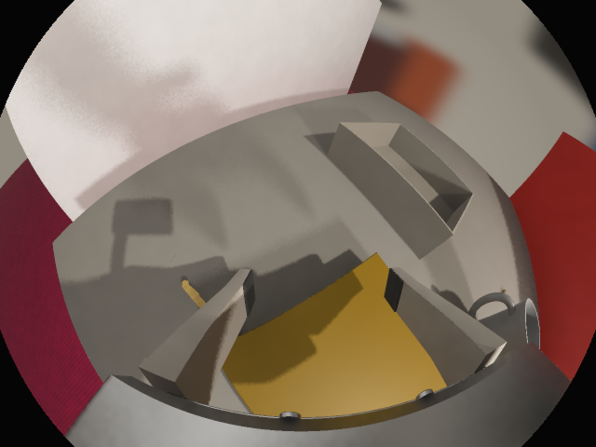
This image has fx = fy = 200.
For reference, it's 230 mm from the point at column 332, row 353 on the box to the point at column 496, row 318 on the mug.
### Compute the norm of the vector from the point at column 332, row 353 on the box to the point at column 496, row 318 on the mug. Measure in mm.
230 mm

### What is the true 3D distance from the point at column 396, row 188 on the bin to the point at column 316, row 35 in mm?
700 mm

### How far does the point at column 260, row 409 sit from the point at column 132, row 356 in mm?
127 mm

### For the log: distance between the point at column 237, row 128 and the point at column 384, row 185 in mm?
276 mm

